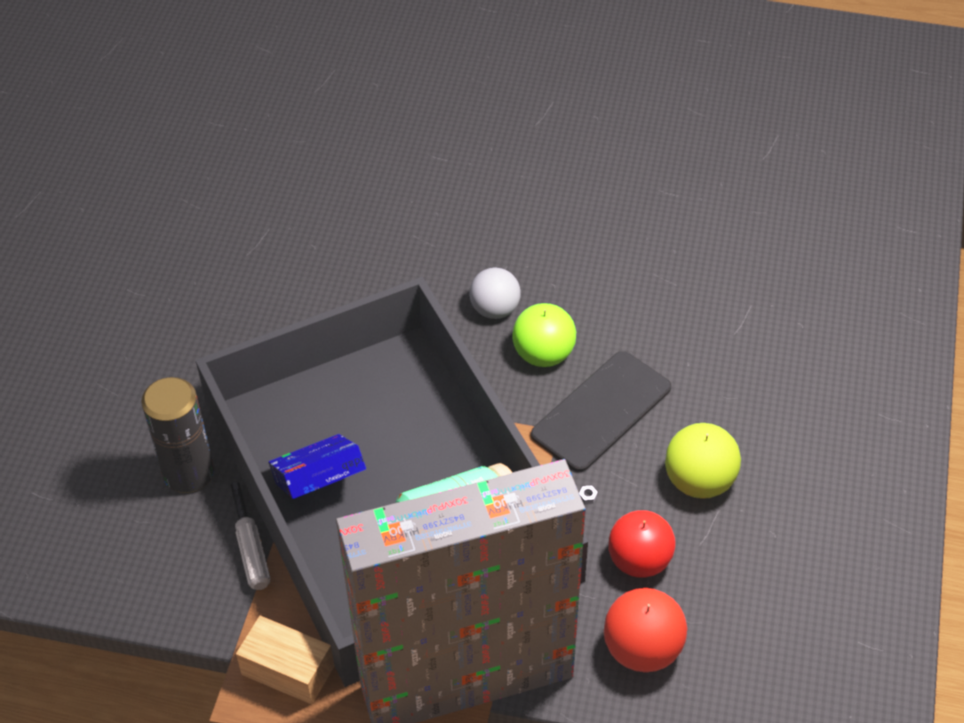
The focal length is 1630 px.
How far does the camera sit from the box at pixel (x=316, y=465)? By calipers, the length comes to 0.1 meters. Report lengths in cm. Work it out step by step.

Real size ≈ 10.0 cm, as given
Edge pixels: (276, 481), (359, 449)
Size in pixels = √((359 - 276)² + (481 - 449)²) = 89 px
Depth = focal length · real size / size in pixels = 1630 · 10.0 / 89 = 183.1 cm
